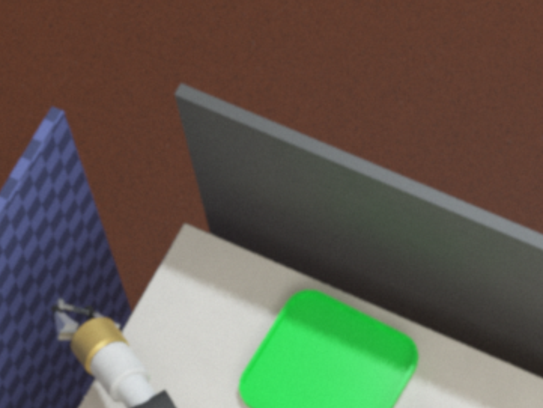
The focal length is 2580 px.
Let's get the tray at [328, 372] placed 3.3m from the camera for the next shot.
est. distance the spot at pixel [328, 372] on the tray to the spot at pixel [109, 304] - 0.65m
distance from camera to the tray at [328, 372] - 3.8m
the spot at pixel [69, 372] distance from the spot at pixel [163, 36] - 0.86m
